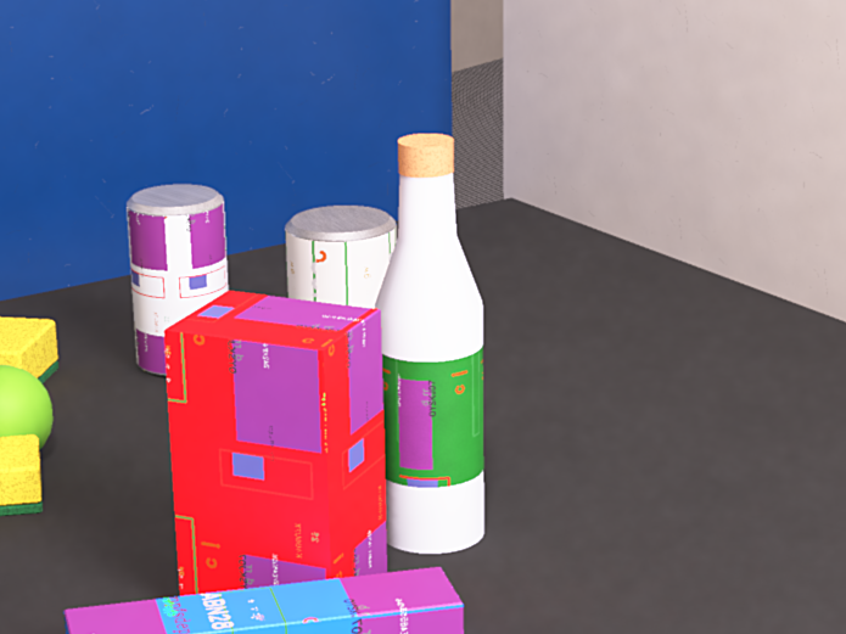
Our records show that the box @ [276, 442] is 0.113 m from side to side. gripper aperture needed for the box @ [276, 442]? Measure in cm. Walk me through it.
Actual size ≈ 11.3 cm (your figure)
There's nothing to calculate: the width is 11.3 cm.
